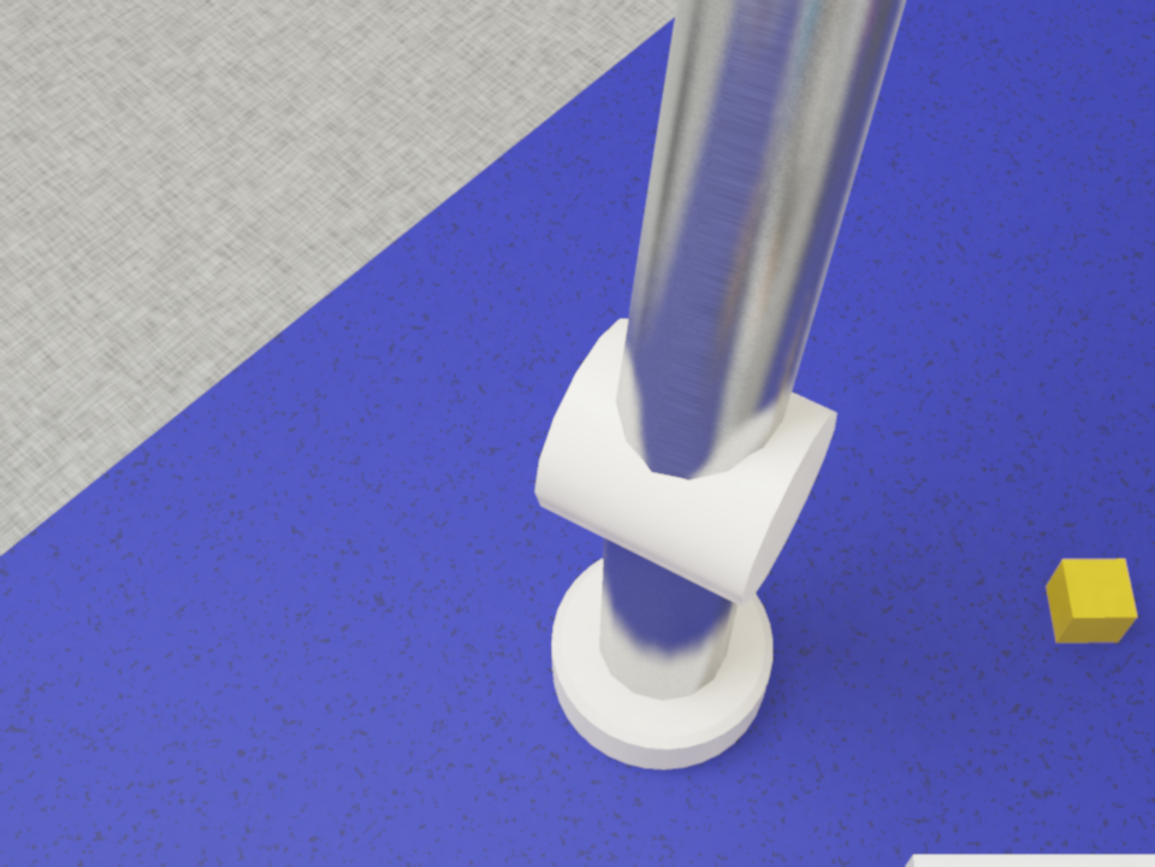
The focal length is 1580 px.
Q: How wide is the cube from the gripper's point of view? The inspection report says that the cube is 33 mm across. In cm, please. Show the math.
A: True size = 3.3 cm, as given
So the width is 3.3 cm.
